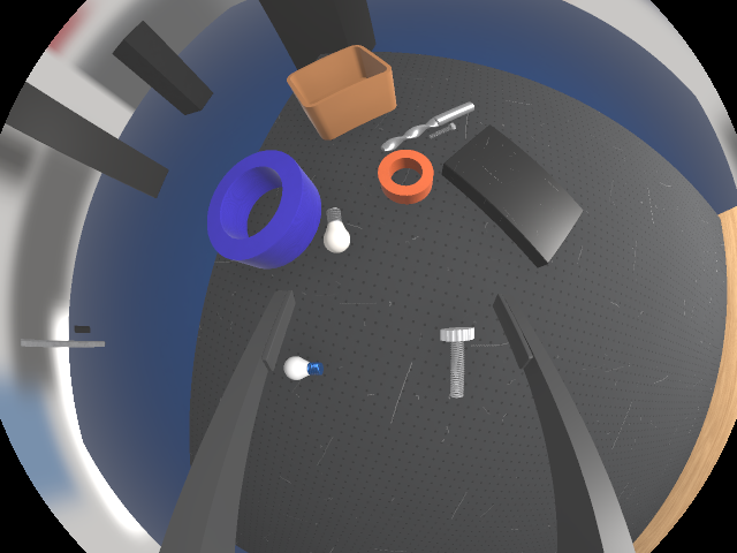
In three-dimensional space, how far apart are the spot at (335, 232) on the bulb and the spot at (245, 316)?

Around 137 millimeters.

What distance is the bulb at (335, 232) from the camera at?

Around 211 millimeters.

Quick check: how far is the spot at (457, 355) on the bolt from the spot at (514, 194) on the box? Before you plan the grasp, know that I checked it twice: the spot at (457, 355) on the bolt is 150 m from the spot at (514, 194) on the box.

That 150 m doesn't fit this picture. I'd estimate 152 millimeters.

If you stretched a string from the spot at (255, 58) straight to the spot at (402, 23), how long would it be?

Around 1238 millimeters.

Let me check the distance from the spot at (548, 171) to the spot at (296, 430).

Around 394 millimeters.

